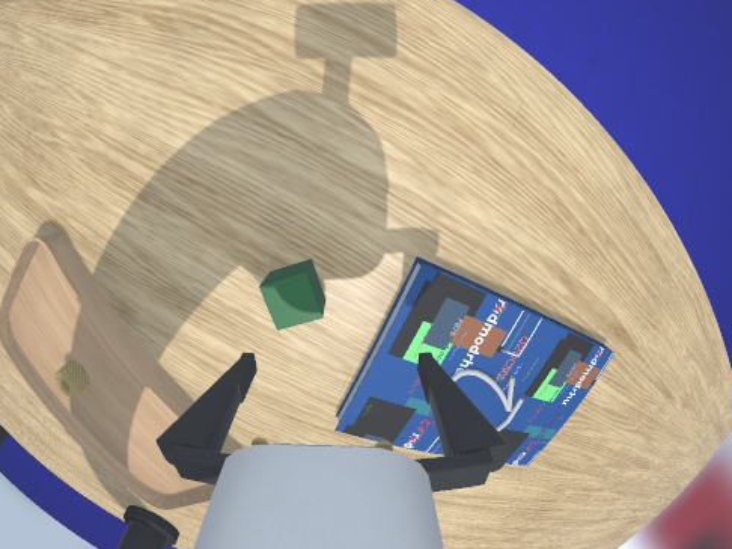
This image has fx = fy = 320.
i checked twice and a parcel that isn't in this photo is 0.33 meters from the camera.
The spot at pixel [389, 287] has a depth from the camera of 0.2 meters.
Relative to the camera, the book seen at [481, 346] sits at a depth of 0.2 meters.
